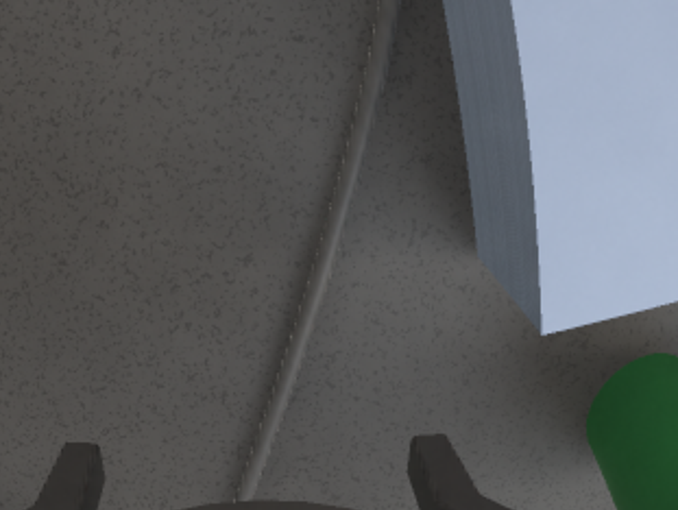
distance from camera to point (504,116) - 15.1 centimetres
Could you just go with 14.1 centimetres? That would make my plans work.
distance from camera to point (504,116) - 15.1 centimetres
